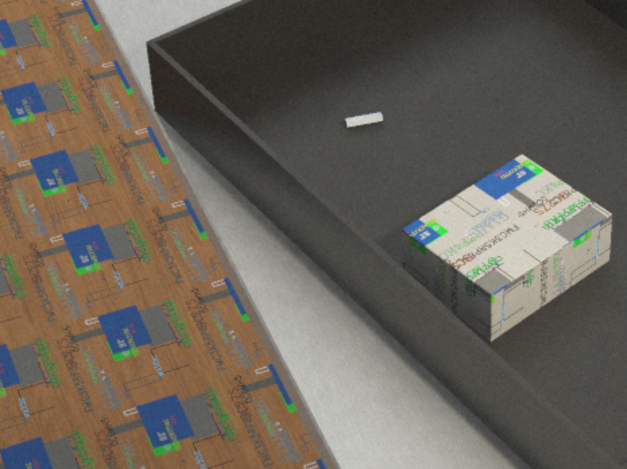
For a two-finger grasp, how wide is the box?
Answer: About 0.14 metres
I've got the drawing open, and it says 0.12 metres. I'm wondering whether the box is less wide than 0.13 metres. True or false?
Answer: True
